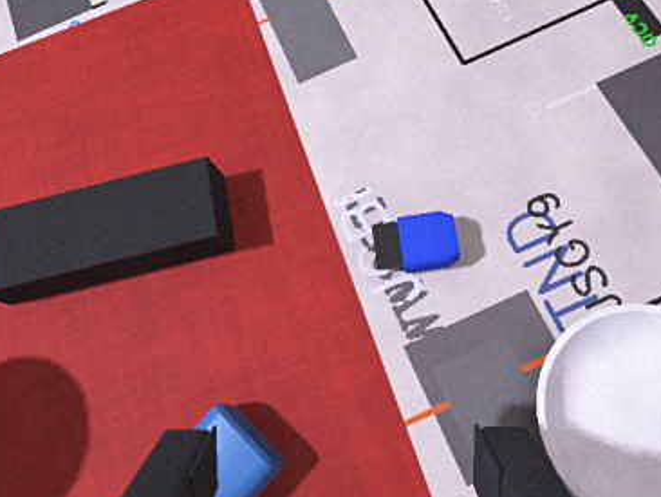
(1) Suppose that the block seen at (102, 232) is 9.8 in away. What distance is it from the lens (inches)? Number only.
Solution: 9.8
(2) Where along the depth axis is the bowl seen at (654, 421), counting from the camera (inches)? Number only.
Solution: 8.3
